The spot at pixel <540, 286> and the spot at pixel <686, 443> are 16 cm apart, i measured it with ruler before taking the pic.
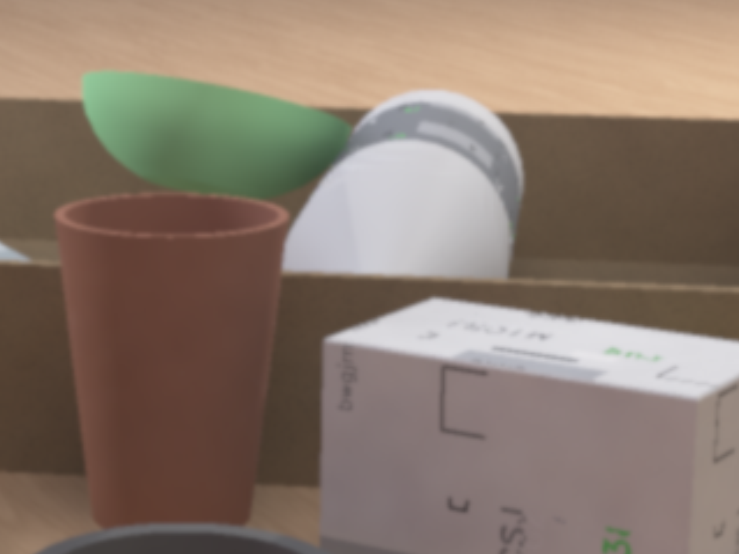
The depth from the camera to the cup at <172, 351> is 75.9 cm.
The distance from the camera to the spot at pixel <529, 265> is 120.1 cm.
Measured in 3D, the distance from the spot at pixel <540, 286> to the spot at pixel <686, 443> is 16 cm.
